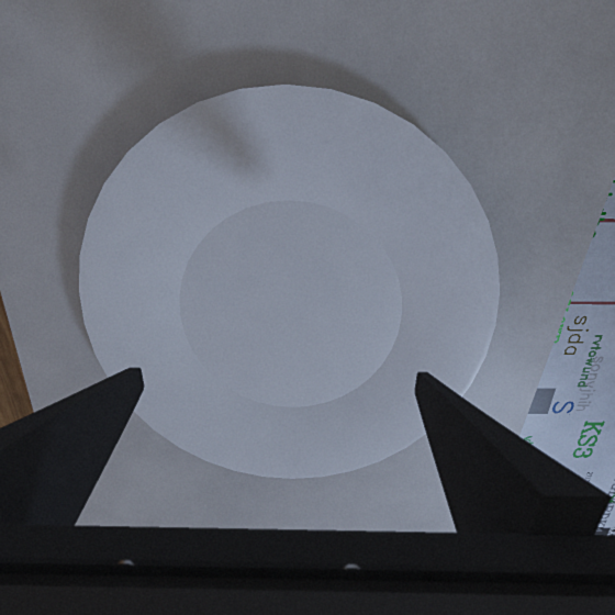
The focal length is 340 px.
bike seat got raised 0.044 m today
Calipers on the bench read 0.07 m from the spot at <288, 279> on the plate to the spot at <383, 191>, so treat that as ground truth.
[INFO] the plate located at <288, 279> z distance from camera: 0.198 m
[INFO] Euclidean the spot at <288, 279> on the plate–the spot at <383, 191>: 0.07 m
